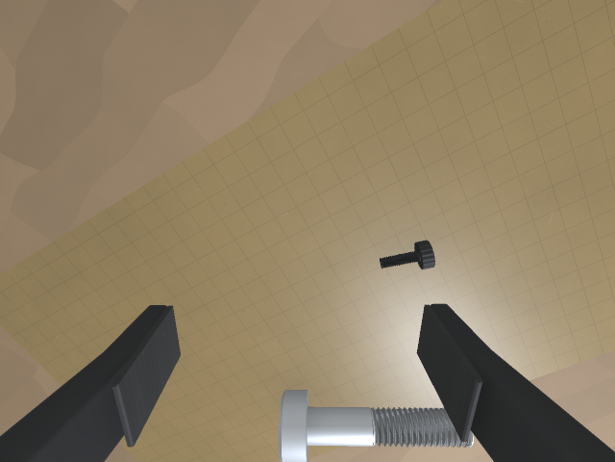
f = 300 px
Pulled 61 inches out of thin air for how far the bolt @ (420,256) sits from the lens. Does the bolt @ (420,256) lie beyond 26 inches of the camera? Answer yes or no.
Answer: no
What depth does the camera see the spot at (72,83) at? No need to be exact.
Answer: 6 inches
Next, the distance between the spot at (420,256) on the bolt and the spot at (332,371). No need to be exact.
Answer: 4 inches
